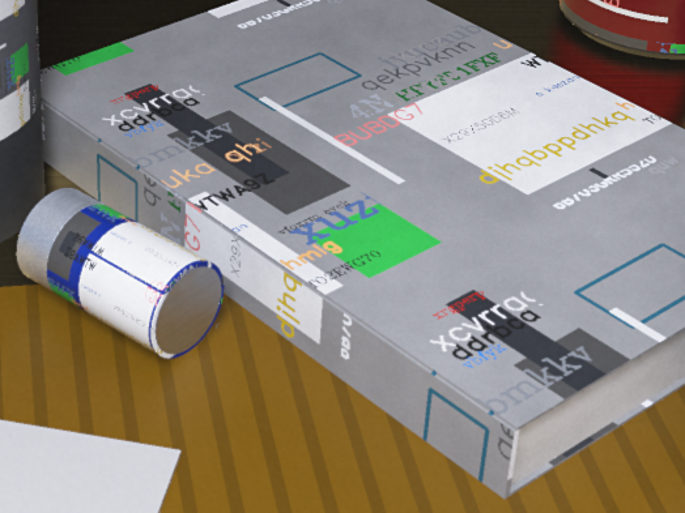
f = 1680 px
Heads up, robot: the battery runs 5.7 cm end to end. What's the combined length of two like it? 11.4 cm.
